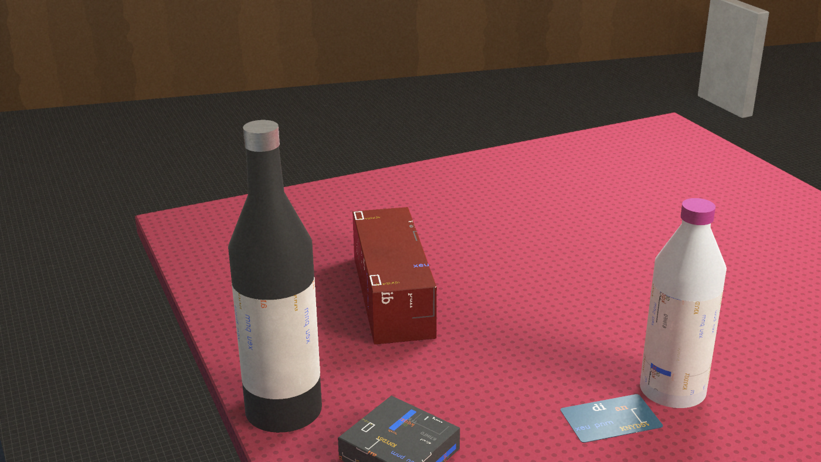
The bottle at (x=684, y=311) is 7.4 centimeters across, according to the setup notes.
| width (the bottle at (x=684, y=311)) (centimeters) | 7.4 |
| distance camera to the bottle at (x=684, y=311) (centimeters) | 109.5 |
